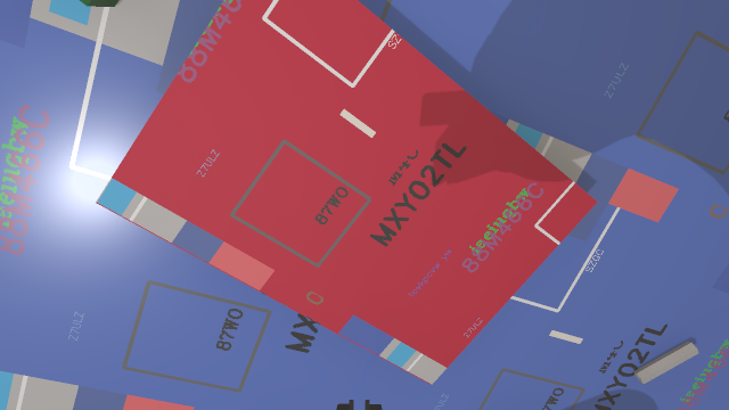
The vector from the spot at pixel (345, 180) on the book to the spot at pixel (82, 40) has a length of 12 cm.
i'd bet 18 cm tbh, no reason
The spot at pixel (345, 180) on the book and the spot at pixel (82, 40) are 12 cm apart.
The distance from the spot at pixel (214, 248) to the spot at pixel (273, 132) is 6 cm.
